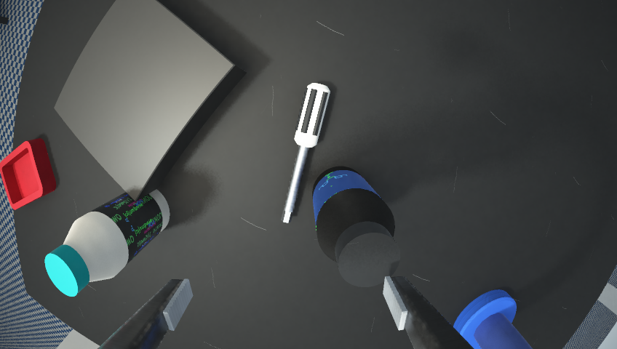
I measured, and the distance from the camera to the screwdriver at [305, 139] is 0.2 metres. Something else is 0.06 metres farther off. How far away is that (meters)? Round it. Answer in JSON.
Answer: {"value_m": 0.26}
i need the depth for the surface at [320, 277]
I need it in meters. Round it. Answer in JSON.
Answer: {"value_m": 0.25}
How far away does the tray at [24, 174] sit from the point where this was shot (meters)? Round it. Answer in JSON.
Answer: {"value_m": 0.21}
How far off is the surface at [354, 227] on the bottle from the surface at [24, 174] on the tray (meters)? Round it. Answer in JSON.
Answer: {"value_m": 0.38}
